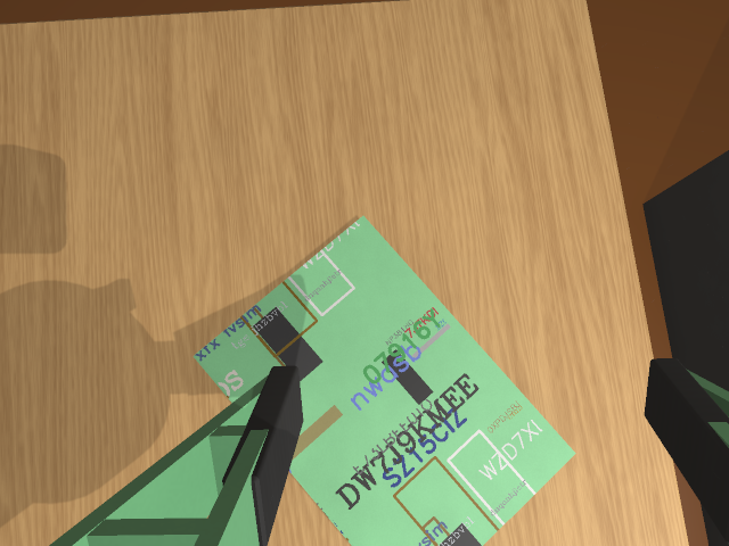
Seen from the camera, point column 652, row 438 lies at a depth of 35 cm.
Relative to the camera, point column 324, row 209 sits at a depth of 37 cm.
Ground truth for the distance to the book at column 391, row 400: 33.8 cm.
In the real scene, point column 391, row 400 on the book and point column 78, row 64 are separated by 27.2 cm, point to point.
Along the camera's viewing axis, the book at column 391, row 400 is 33.8 cm out.
